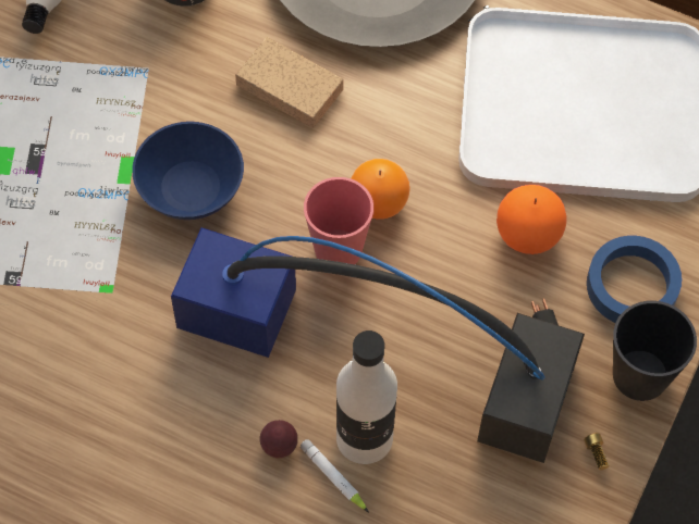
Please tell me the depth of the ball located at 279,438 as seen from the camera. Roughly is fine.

About 6 ft.

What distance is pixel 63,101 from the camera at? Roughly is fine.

About 7 ft.

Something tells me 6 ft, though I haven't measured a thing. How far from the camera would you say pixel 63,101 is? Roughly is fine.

About 7 ft.

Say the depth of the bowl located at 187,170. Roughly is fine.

About 6 ft.

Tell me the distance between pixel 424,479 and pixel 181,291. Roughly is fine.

About 1 ft.

